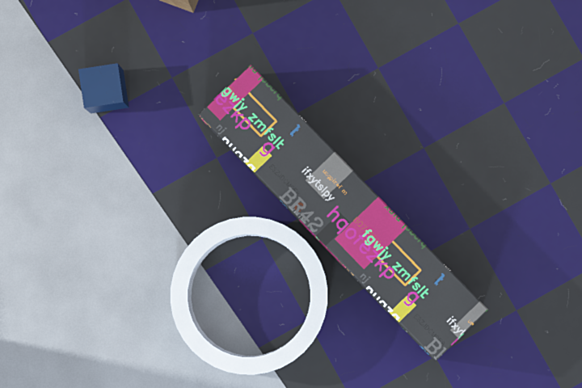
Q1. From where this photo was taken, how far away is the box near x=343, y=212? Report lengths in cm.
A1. 80.9 cm

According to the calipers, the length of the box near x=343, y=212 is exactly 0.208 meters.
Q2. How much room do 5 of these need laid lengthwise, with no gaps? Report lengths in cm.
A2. 104 cm

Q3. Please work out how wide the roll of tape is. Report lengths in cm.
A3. 9.6 cm

